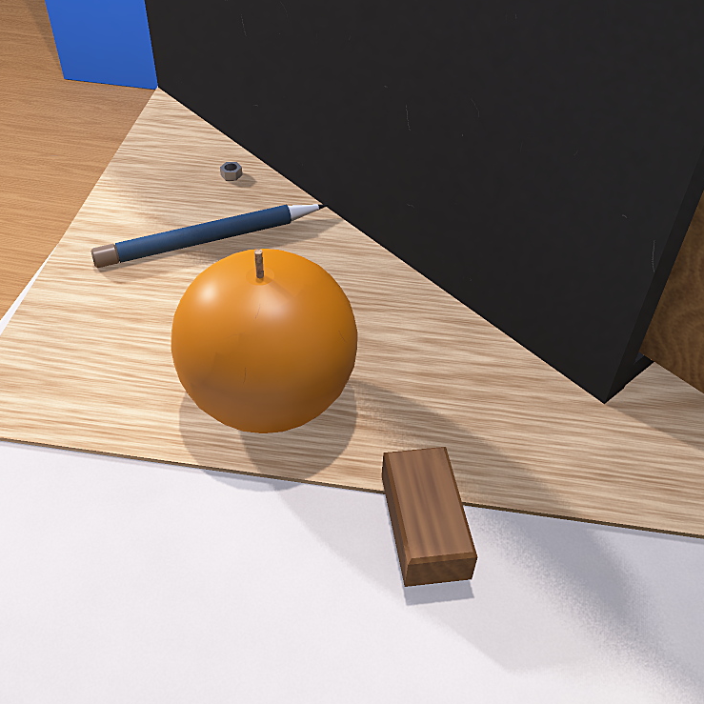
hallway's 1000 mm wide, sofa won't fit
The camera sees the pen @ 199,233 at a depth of 352 mm.
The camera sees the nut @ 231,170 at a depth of 391 mm.
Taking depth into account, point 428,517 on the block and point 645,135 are 129 mm apart.
